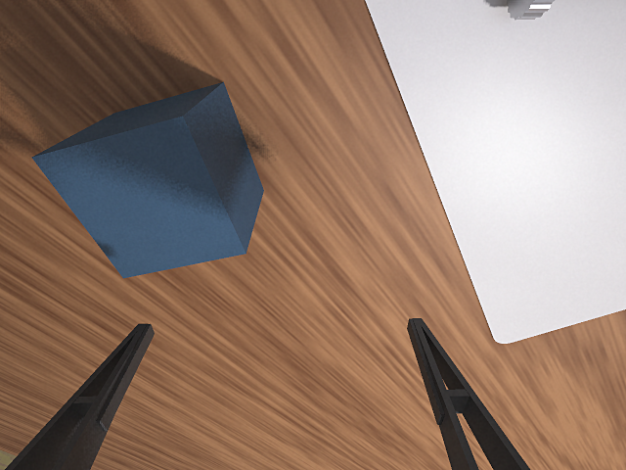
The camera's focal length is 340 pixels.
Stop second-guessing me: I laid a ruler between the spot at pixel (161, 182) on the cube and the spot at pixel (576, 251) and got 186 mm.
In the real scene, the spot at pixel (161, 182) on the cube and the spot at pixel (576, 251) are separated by 186 mm, point to point.
